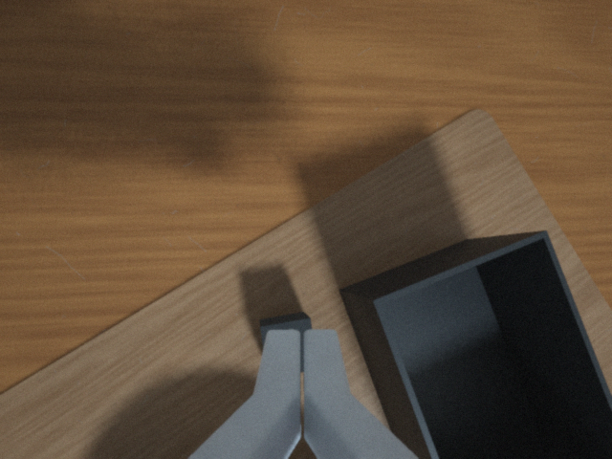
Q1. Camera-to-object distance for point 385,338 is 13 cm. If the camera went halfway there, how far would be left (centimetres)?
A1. 6.5 cm

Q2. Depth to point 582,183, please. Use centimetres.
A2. around 20.6 cm

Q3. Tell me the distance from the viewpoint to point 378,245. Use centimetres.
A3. around 18.6 cm

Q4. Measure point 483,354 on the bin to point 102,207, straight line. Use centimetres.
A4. around 19.3 cm

